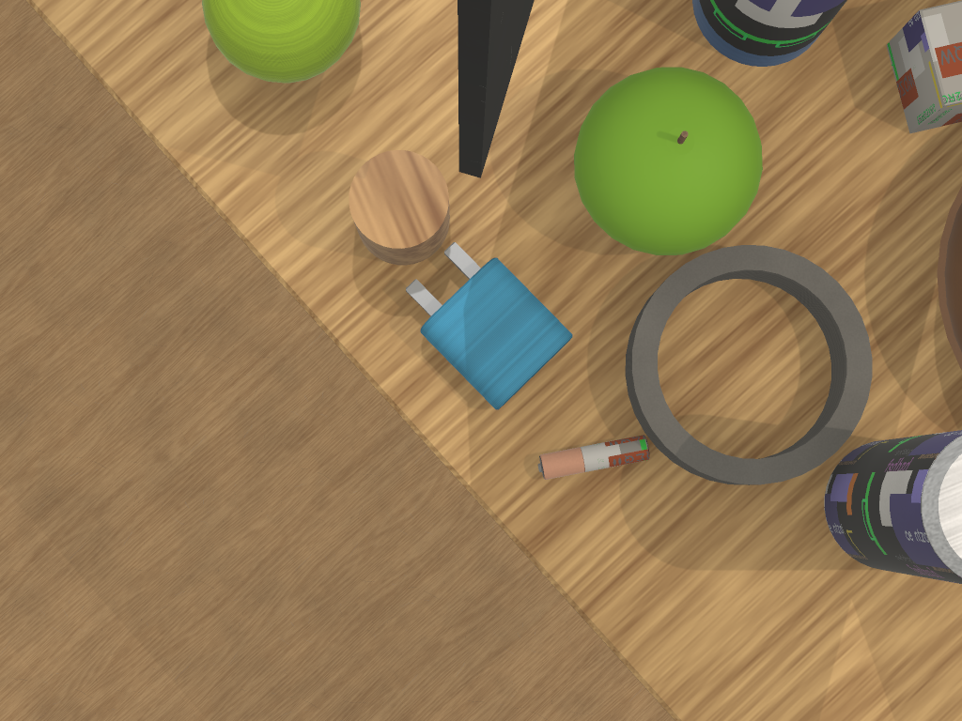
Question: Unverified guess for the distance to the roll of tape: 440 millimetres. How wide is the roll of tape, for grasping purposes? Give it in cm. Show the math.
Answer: Distance: about 57.6 cm
Edge pixels: (626, 365), (871, 365)
Size in the image = 871 - 626 = 245 px
Focal length: about 1440 px
Actual size = distance * size in the image / focal length = 57.6 * 245 / 1440 = 9.8 cm
